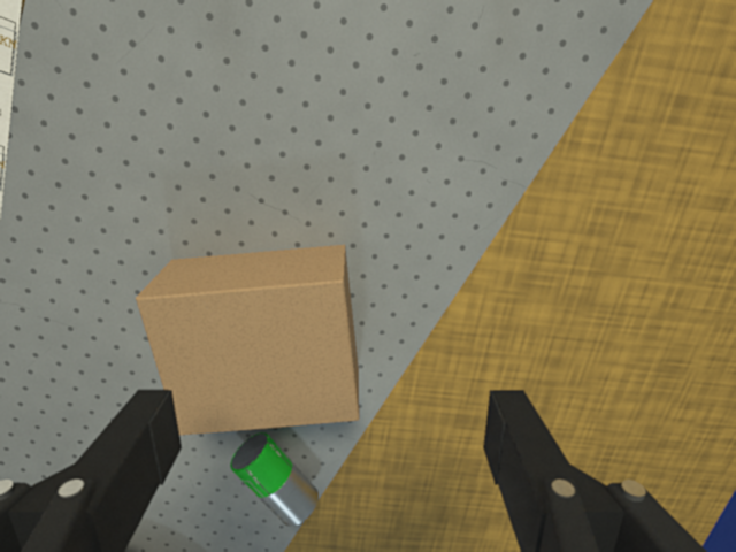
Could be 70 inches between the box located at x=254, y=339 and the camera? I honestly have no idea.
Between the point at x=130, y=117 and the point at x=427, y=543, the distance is 12 inches.
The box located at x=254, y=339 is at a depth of 8 inches.
